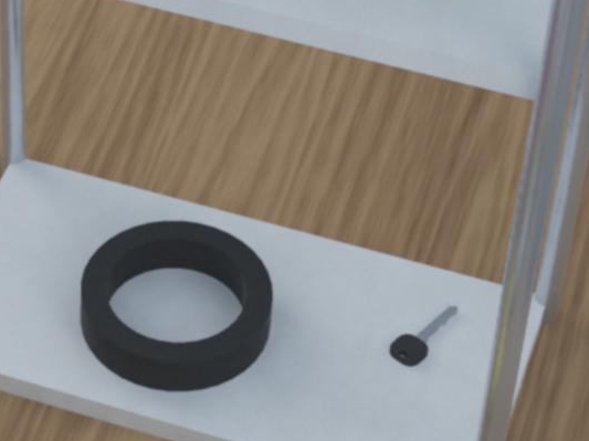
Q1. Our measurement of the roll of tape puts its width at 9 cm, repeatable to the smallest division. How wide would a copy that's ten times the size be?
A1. 90 cm

